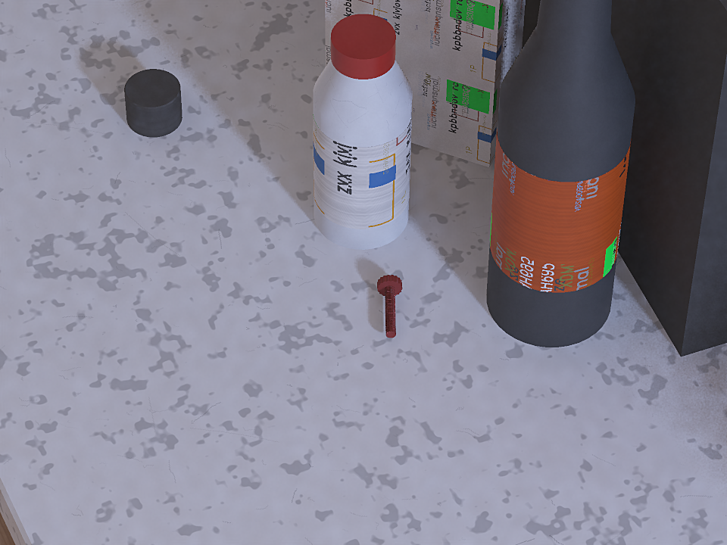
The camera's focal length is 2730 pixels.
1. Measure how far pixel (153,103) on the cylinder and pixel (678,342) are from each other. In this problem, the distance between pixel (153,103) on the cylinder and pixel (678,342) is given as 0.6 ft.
0.6 ft
